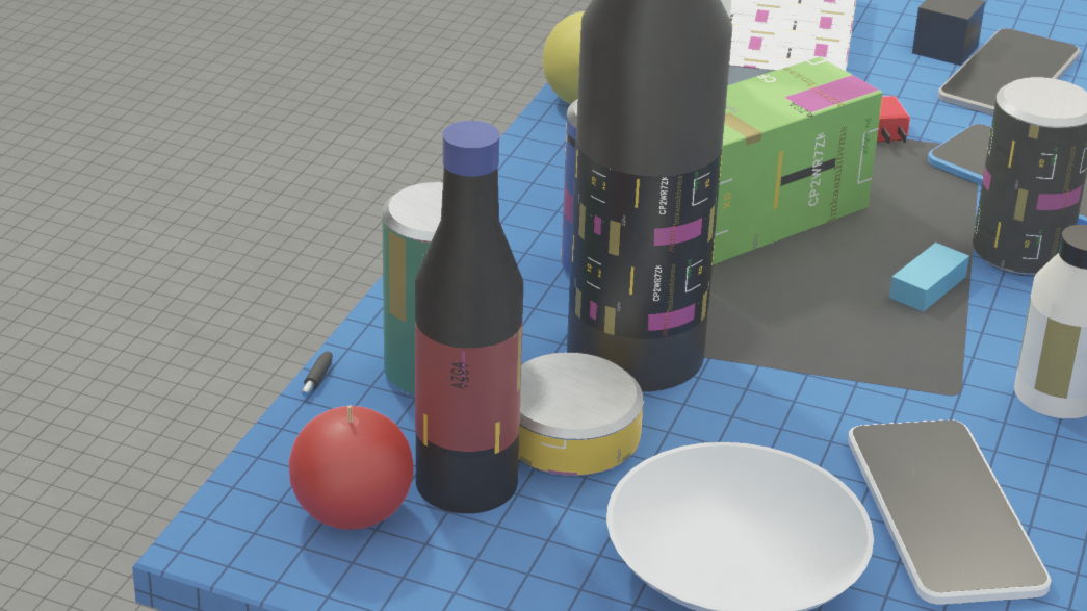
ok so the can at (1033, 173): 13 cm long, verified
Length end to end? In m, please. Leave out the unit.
0.13
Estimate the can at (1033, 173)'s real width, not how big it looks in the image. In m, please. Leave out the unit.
0.063
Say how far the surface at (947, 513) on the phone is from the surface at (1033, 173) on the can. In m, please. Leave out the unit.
0.28
